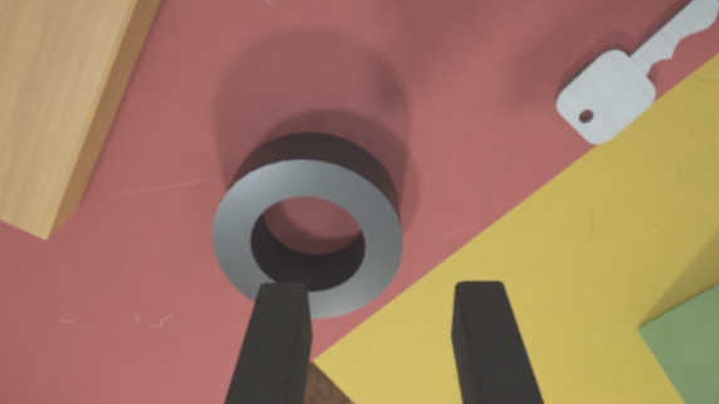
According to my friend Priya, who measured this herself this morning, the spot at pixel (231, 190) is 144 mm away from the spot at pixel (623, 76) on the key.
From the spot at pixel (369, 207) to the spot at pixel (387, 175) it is 22 mm.
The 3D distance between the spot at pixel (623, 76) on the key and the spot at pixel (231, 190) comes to 144 mm.
